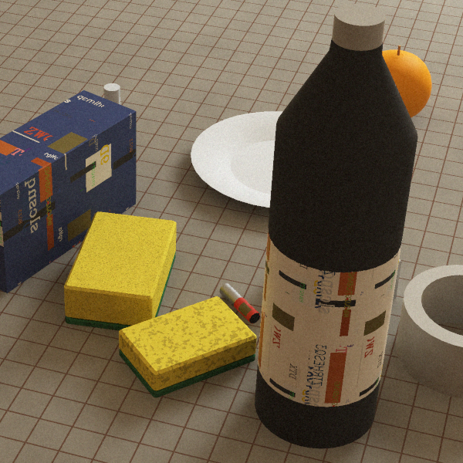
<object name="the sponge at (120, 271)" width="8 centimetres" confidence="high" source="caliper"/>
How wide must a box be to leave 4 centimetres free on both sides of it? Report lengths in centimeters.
16 centimetres
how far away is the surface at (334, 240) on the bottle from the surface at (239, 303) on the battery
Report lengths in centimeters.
approximately 23 centimetres
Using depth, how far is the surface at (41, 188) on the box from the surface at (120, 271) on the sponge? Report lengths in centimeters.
approximately 9 centimetres
